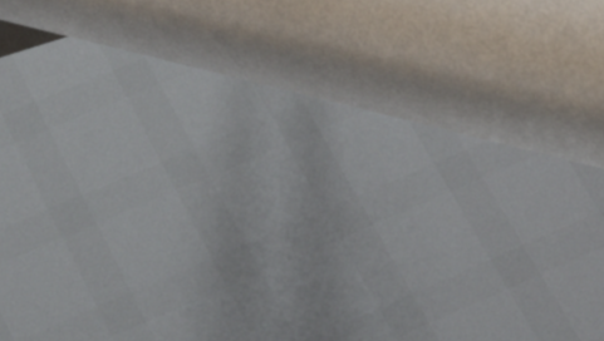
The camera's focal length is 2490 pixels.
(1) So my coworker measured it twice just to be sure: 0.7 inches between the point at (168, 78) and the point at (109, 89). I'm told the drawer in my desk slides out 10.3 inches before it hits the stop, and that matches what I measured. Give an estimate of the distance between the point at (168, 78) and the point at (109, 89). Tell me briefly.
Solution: From what you told me, 0.7 inches.
